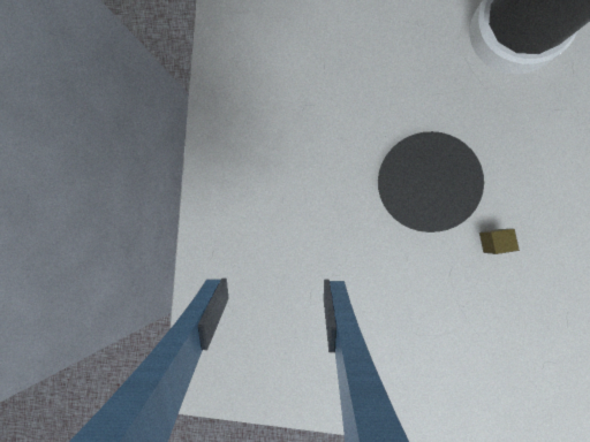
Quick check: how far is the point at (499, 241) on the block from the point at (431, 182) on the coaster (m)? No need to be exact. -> Roughly 0.08 metres
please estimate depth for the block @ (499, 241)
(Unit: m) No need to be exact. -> Roughly 0.26 metres
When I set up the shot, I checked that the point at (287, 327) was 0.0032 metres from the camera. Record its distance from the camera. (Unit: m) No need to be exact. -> About 0.29 metres, going by the photo. Is 0.0032 metres a typo?
